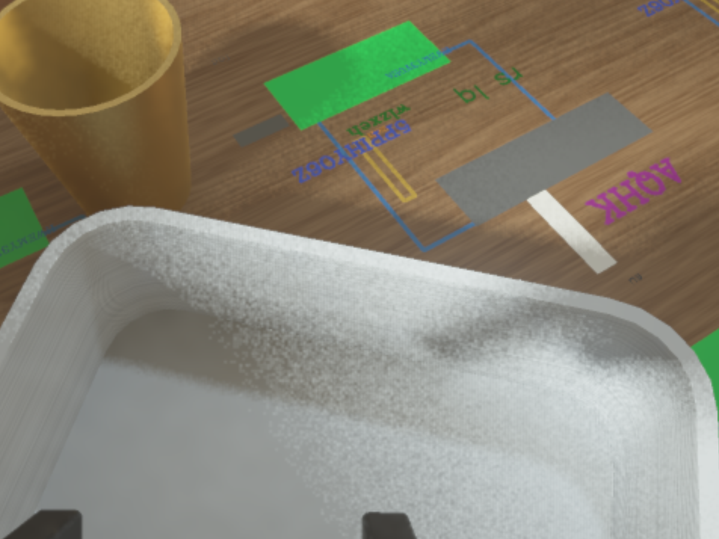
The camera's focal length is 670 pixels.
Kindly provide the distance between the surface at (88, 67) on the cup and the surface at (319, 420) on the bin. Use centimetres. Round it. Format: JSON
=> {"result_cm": 19}
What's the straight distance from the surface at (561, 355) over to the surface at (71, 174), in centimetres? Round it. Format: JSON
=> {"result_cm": 21}
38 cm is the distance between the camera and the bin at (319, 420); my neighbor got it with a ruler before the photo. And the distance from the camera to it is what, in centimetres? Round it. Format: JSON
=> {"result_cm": 38}
